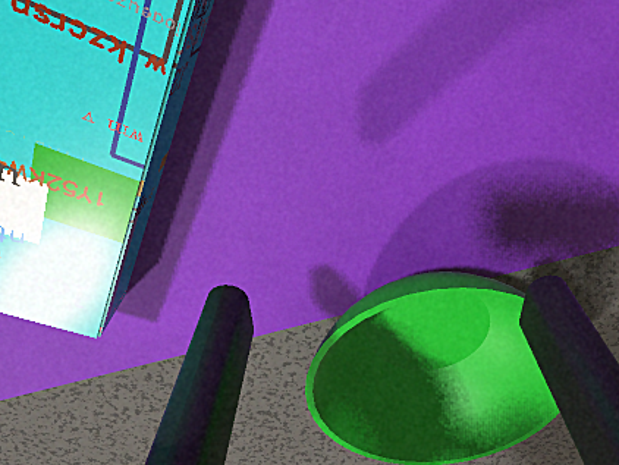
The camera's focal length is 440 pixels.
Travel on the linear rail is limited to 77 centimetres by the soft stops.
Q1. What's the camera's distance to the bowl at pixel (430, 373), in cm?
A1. 22

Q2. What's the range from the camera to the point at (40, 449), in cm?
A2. 28

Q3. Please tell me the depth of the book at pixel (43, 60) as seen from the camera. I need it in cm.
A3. 12

